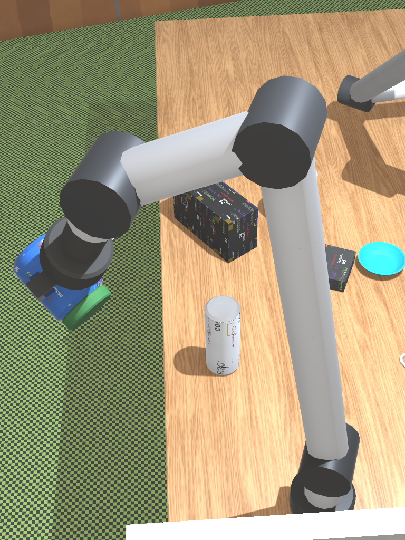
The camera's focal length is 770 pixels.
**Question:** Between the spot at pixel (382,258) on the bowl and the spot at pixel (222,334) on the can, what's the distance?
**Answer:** 400mm

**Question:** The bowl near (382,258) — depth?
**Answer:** 1386mm

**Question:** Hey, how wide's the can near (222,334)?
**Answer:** 52mm

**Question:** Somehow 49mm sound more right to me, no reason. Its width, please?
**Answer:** 52mm

